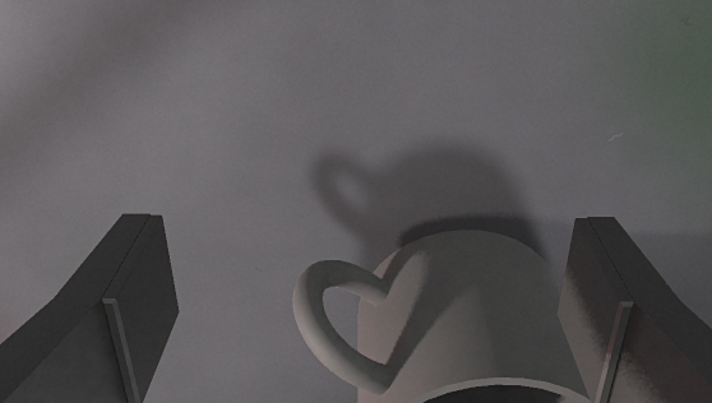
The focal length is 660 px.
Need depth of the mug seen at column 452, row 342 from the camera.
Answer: 207 mm
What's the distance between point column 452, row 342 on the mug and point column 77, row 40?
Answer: 156 mm
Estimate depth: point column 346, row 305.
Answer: 278 mm
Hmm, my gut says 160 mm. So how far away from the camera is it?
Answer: 278 mm
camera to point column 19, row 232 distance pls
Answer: 260 mm
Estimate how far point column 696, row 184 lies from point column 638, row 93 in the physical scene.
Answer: 47 mm
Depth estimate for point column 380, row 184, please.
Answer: 247 mm
